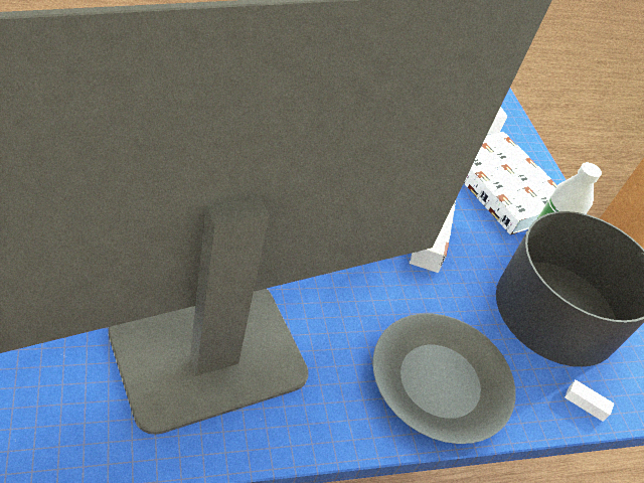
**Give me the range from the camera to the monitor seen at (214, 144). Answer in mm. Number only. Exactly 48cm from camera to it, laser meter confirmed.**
480

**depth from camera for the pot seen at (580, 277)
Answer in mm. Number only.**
881

